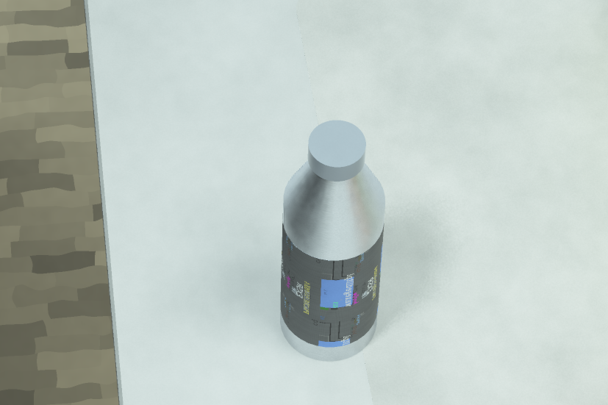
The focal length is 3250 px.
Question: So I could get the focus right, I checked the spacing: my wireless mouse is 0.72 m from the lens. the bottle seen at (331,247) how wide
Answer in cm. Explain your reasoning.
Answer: Distance ≈ 173.6 cm
Endpoints: (282, 238), (382, 242)
Size in the image = √((382 - 282)² + (242 - 238)²) = 100 px
Physical size = distance · size in the image / focal length = 173.6 · 100 / 3250 = 5.3 cm
